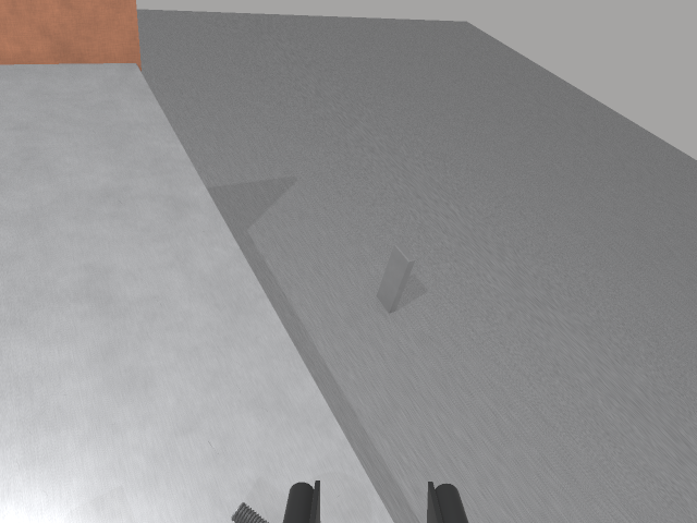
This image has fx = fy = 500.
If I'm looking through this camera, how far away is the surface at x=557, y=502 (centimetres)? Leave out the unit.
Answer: 160.4
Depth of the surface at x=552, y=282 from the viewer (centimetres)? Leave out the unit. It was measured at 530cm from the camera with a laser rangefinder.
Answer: 530
